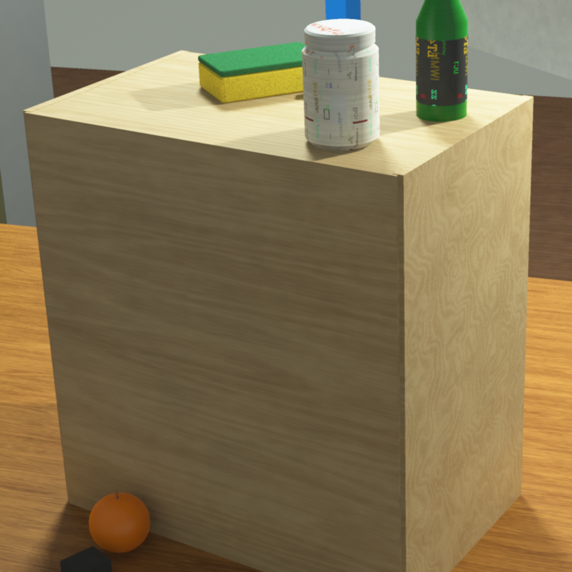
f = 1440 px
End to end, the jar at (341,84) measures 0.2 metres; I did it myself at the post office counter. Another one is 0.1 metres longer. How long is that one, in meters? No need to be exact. 0.3 metres
